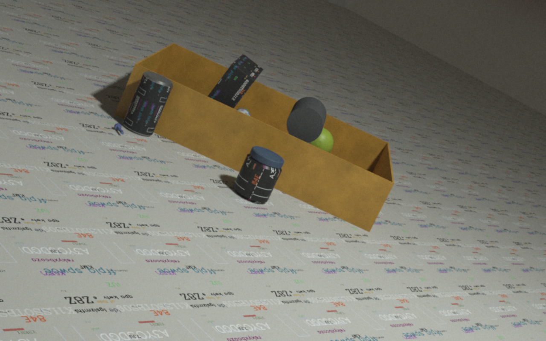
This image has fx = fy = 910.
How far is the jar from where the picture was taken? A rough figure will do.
178 cm
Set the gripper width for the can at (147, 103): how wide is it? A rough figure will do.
6 cm
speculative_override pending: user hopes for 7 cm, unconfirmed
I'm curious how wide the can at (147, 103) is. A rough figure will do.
6 cm
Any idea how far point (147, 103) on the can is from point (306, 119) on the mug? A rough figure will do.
34 cm
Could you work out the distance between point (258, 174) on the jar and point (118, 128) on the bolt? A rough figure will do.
30 cm
